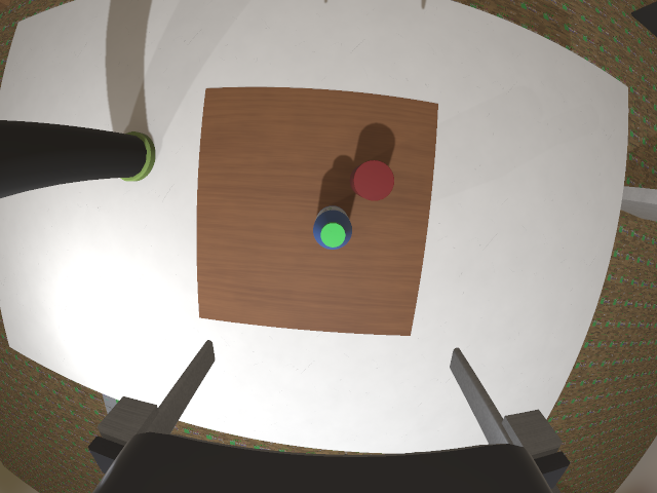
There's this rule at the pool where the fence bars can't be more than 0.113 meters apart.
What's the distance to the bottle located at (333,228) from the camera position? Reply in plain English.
The bottle located at (333,228) sits 0.386 meters from the camera.

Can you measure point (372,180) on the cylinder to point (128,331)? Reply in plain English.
Measured point to point, point (372,180) on the cylinder and point (128,331) are 0.566 meters apart.

